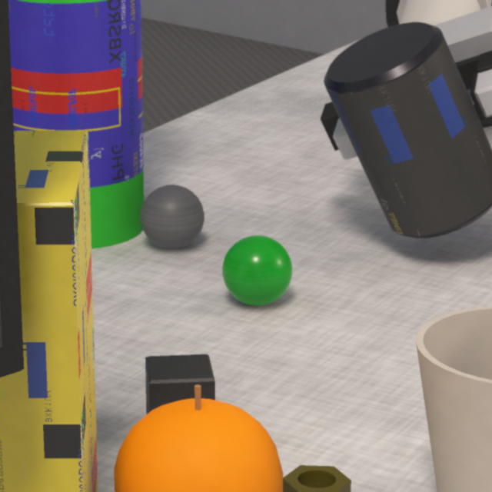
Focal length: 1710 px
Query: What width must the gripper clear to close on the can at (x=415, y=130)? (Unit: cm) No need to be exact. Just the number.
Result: 7
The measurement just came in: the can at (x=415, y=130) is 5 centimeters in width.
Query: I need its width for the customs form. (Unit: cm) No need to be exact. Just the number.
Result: 5
